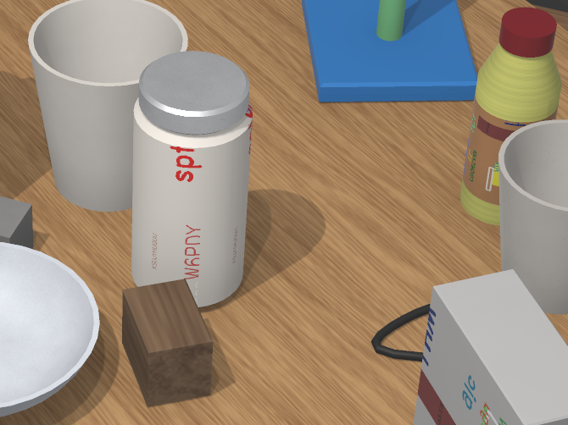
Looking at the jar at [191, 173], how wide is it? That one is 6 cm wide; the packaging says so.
6 cm

